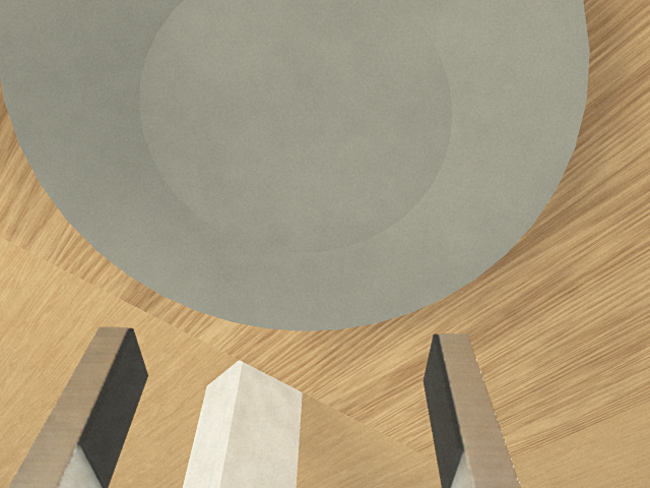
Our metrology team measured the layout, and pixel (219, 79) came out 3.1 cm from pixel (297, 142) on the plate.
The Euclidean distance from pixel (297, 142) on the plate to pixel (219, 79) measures 3.1 cm.
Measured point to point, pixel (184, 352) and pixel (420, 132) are 110.2 cm apart.
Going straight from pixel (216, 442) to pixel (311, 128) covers 100.7 cm.
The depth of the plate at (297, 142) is 16.4 cm.
